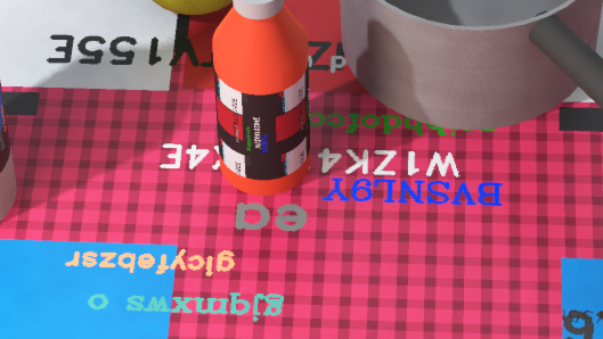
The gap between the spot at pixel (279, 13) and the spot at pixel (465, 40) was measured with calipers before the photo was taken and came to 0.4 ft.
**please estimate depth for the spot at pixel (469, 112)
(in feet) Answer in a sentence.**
That's 5.1 ft.

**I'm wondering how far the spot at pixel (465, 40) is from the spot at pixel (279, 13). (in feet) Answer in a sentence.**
It comes to 0.4 ft.

